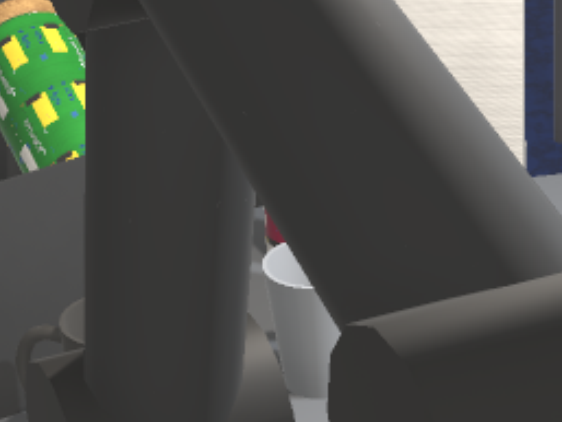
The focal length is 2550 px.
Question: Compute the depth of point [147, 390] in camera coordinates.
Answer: 123 cm

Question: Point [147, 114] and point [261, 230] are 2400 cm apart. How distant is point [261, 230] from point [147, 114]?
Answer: That 2400 cm doesn't fit this picture. I'd estimate 79 cm.

